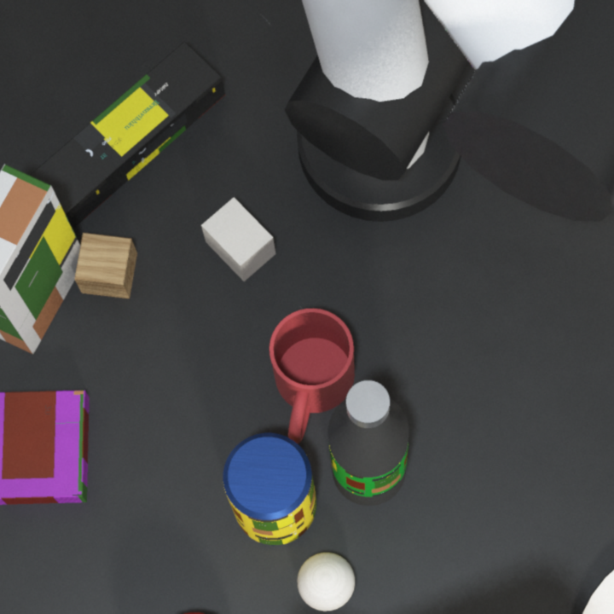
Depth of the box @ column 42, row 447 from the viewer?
146 centimeters
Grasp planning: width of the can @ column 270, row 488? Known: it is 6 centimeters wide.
6 centimeters
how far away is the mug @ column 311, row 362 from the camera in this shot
142 centimeters
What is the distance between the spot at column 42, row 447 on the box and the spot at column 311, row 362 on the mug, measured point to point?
21 centimeters
